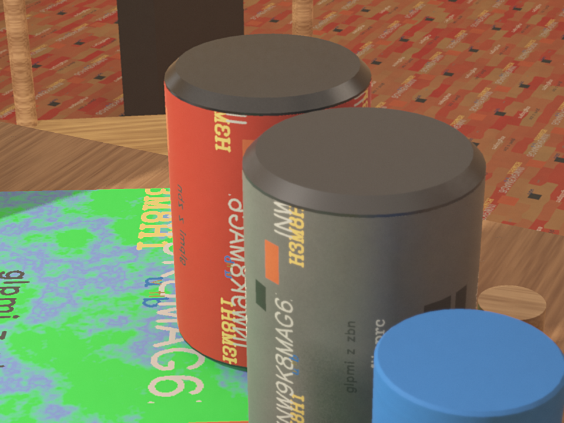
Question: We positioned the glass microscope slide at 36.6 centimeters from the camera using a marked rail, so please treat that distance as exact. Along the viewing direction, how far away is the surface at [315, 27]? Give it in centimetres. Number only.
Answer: 352.7

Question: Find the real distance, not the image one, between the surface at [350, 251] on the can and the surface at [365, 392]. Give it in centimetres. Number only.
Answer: 4.8

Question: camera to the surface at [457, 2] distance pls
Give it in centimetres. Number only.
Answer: 372.3

